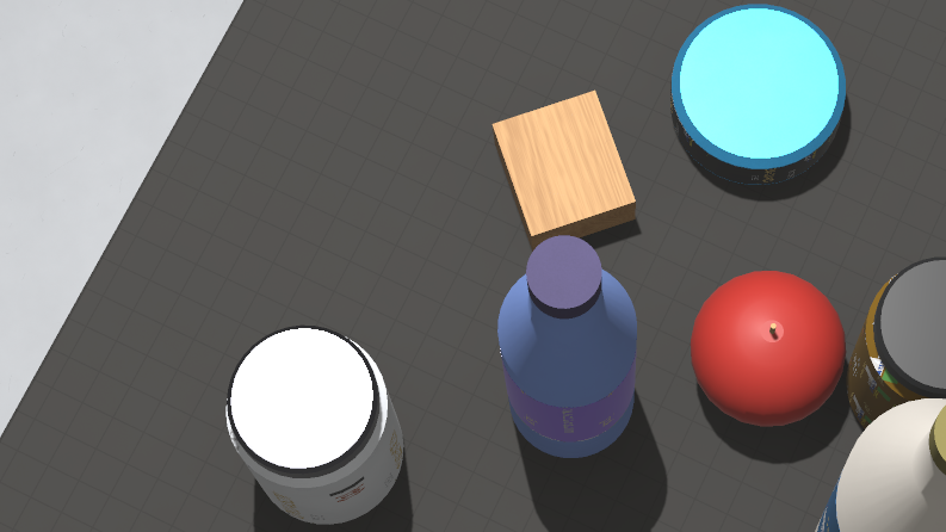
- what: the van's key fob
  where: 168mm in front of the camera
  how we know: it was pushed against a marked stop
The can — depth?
Approximately 1270mm.
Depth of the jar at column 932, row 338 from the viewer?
Depth: 1137mm.
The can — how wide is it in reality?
The can: about 84mm.
